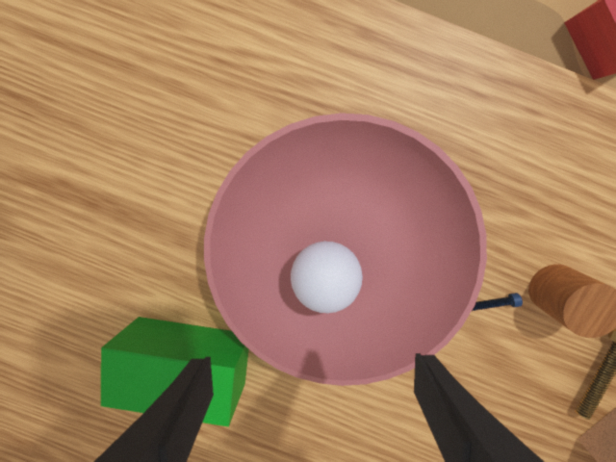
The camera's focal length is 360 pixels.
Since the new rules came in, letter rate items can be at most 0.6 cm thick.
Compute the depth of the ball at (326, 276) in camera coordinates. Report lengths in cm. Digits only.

16.7

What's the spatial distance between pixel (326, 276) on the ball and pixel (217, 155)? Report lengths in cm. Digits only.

9.2

